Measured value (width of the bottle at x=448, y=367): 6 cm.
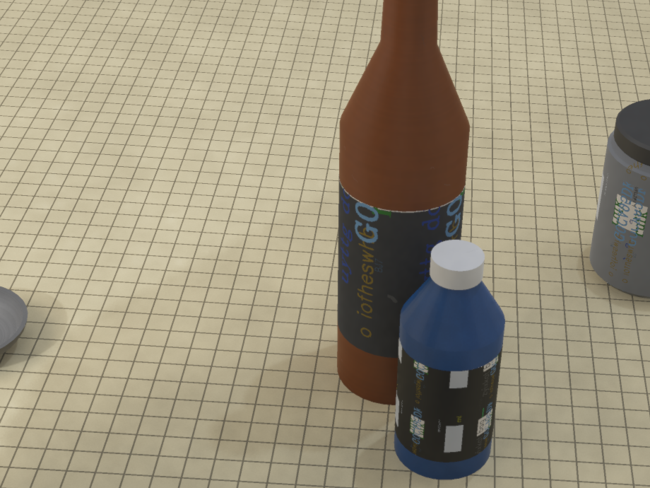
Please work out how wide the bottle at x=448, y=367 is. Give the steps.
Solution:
Physical span ≈ 6.0 cm (given)
Answer: 6.0 cm
